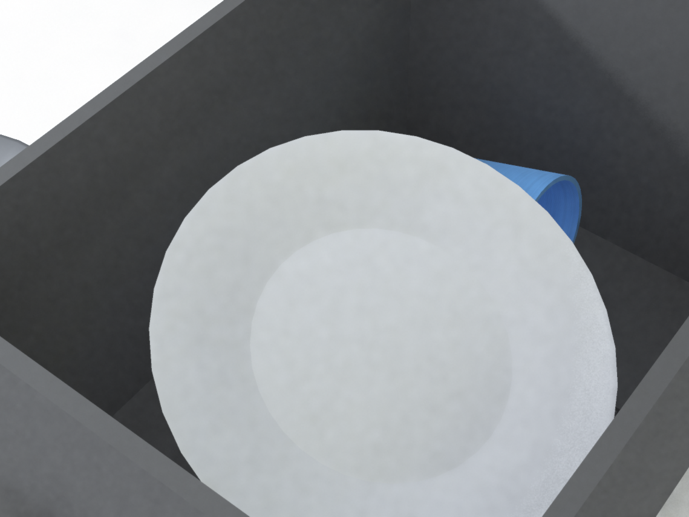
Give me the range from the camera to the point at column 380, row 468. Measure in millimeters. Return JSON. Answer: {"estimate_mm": 590}
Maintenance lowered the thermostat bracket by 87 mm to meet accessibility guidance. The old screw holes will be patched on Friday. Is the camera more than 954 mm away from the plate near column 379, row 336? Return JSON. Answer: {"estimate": false}
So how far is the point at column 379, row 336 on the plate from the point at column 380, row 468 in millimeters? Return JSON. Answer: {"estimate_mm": 71}
